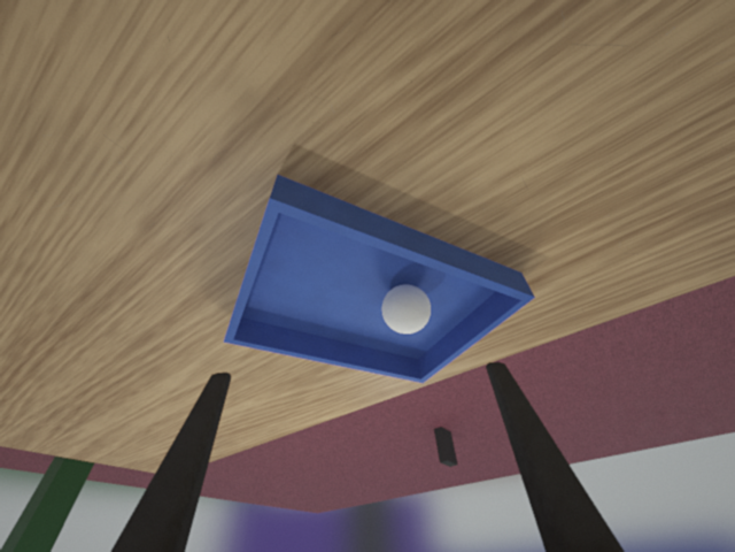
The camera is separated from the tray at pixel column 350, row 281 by 26.3 centimetres.
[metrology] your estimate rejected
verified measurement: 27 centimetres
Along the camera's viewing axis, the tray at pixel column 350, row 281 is 27 centimetres out.
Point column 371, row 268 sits 26 centimetres from the camera.
